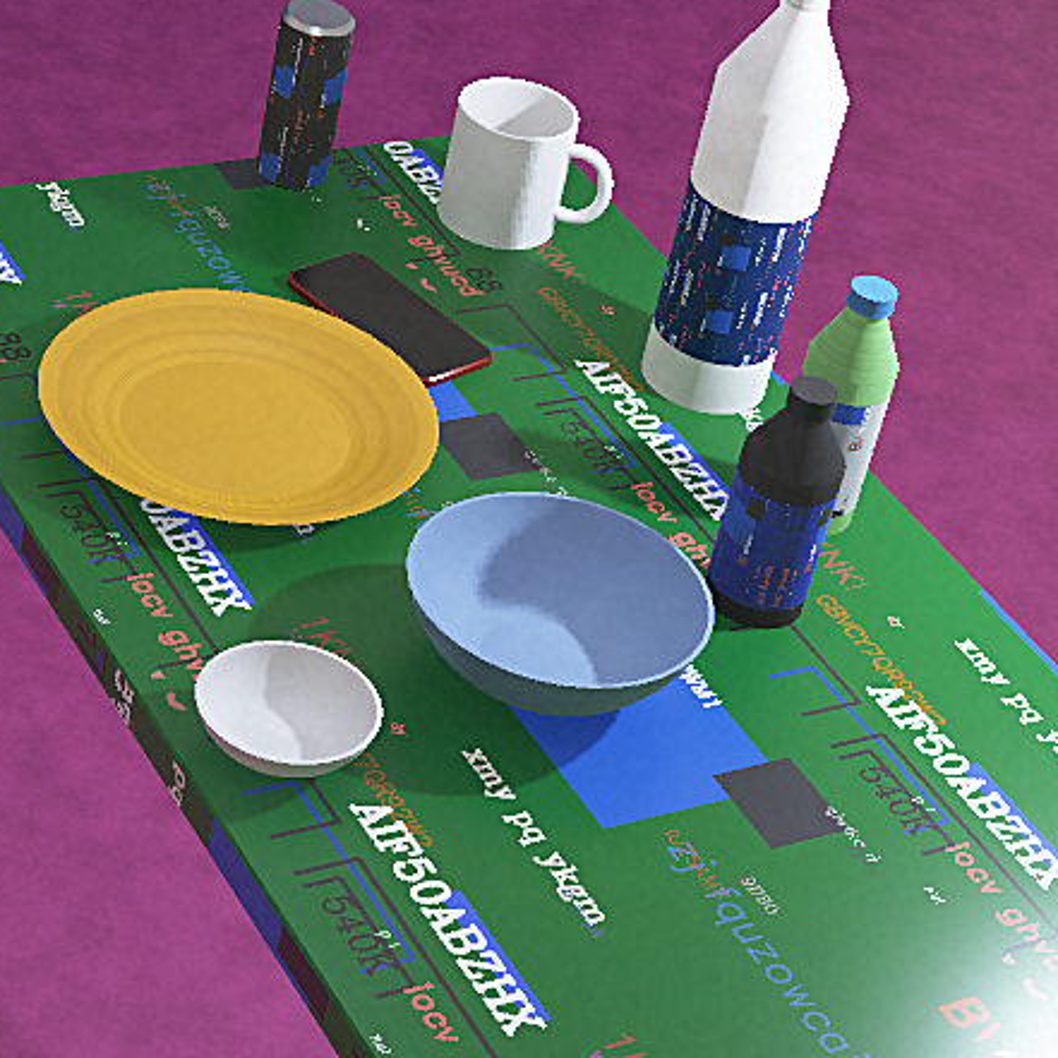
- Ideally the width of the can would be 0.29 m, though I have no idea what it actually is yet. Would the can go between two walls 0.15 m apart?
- Yes.
